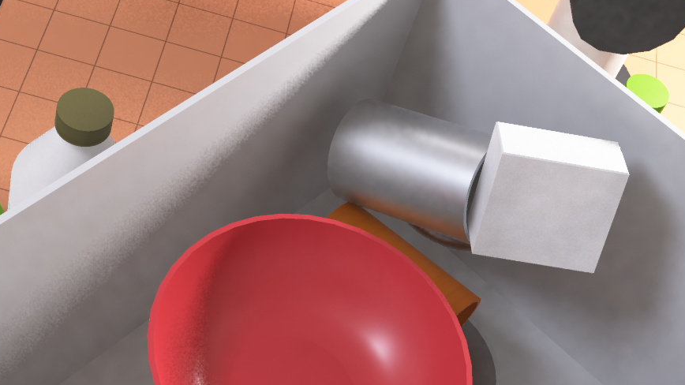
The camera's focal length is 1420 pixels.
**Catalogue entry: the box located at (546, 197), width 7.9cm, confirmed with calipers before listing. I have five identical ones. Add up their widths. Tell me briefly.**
It works out to 39.5cm.

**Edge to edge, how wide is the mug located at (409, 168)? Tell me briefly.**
6.4cm

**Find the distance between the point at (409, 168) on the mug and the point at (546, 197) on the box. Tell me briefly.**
I get 8.6cm.

